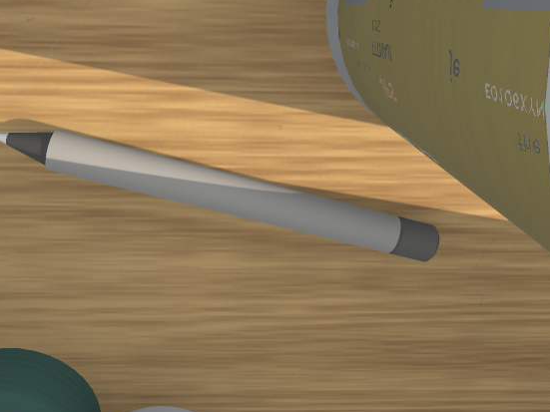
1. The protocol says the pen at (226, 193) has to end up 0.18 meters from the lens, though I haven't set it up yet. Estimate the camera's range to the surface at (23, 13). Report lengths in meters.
I'd estimate 0.126 meters.
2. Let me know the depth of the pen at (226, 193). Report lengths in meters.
Its depth is about 0.137 meters.
